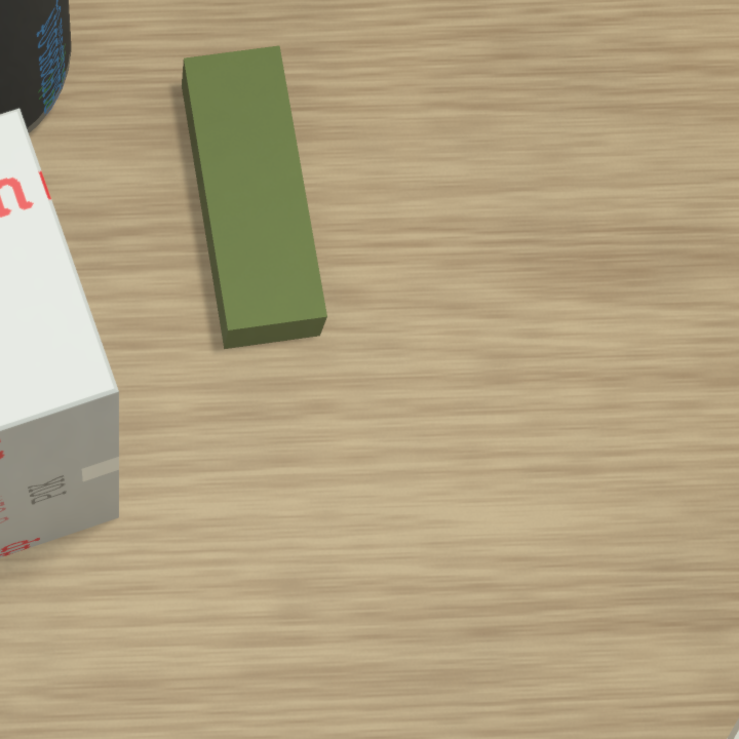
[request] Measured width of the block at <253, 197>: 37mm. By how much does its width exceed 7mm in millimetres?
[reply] 30mm
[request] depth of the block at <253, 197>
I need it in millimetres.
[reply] about 692mm
